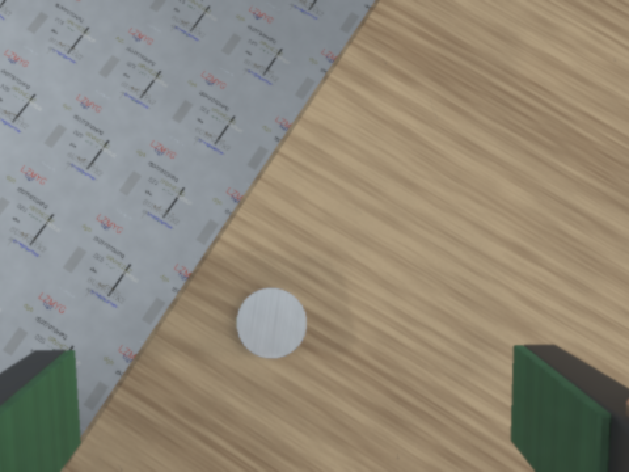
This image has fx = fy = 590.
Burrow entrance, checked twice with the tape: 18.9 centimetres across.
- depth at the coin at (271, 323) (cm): 19.6
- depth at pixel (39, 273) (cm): 104.3
